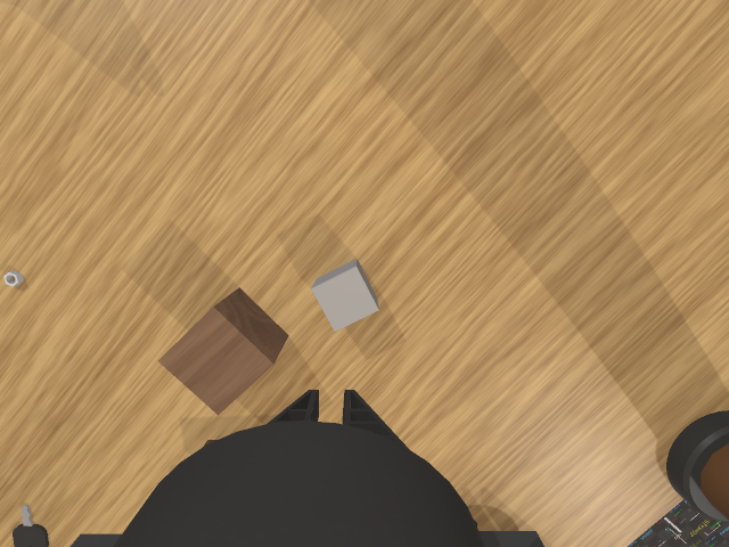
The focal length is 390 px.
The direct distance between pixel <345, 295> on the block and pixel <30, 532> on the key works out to 35.1 cm.
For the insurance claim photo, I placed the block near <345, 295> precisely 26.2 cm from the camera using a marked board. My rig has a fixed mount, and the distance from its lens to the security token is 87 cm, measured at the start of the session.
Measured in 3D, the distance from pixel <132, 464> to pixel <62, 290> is 15.4 cm.
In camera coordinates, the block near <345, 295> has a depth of 26.2 cm.
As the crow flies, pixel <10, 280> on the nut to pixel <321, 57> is 28.2 cm.
